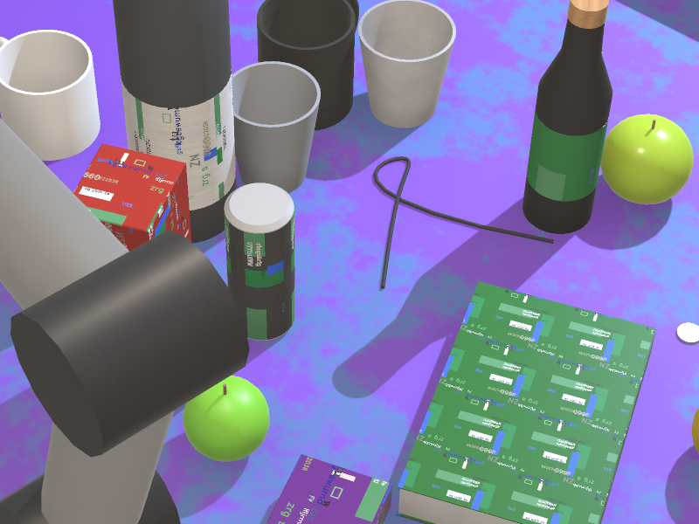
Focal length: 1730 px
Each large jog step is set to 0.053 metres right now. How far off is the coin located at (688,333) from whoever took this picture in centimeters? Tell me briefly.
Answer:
About 140 centimetres from the camera.
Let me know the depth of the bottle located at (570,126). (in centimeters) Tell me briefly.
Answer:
I'd say 138.3 centimetres.
